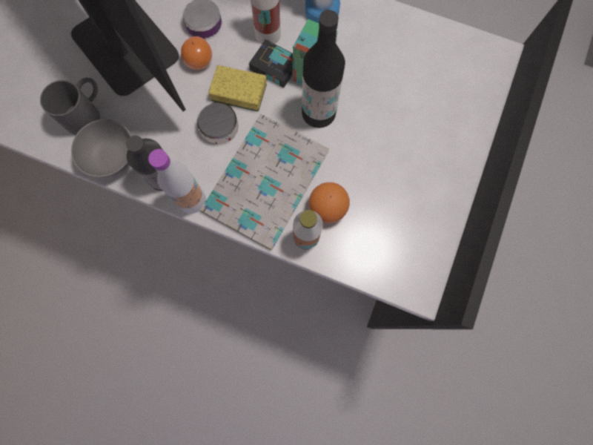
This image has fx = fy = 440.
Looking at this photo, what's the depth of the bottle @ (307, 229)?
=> 0.765m
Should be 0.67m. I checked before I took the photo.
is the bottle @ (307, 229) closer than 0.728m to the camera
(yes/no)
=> yes
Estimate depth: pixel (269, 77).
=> 0.849m
